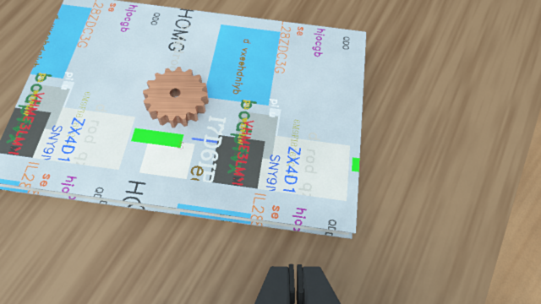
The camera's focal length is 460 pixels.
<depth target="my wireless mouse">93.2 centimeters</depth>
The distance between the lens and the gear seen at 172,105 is 24.4 centimeters.
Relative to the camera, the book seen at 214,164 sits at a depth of 23.8 centimeters.
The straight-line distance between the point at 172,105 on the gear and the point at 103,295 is 10.1 centimeters.
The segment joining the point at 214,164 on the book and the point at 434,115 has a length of 13.3 centimeters.
